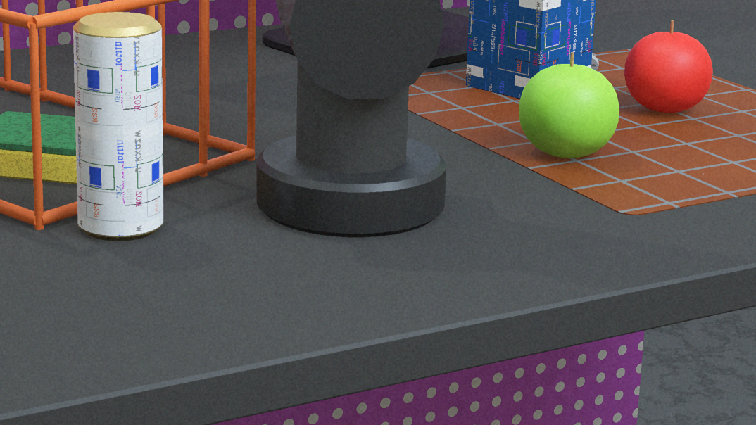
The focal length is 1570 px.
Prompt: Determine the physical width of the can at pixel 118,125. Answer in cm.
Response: 5.2

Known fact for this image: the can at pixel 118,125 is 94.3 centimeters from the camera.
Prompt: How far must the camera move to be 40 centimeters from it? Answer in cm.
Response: 54.3

